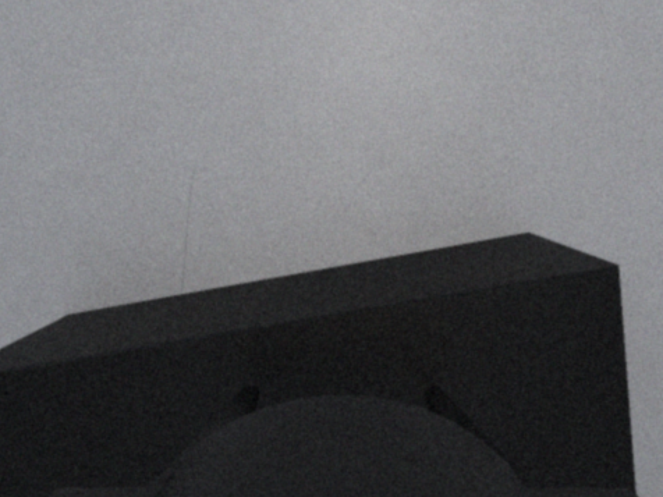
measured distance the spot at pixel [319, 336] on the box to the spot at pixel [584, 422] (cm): 9.3
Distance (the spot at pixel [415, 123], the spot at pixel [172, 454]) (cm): 16.7
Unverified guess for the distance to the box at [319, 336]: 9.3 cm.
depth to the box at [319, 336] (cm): 13.8
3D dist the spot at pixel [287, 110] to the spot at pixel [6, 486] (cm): 18.5
